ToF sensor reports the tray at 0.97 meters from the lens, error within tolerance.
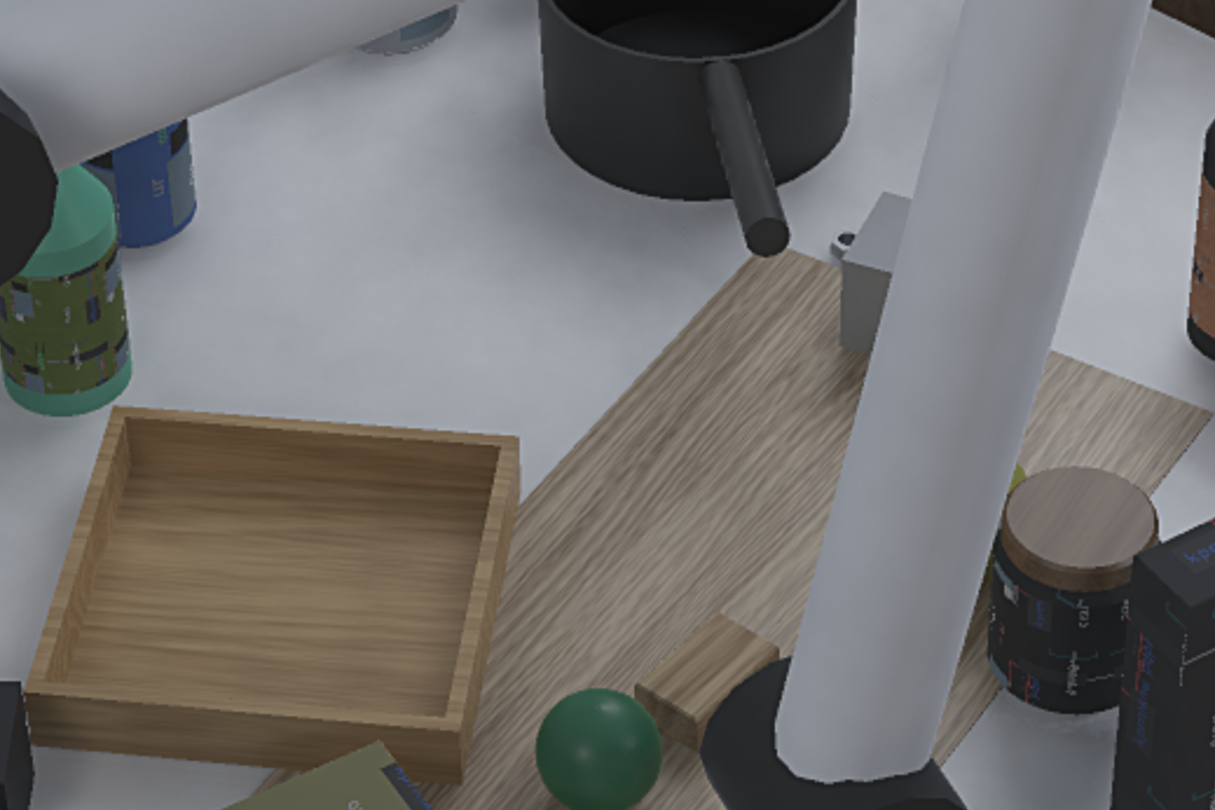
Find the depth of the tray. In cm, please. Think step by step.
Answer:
Distance = 97.0 cm, as given
Answer: 97.0 cm
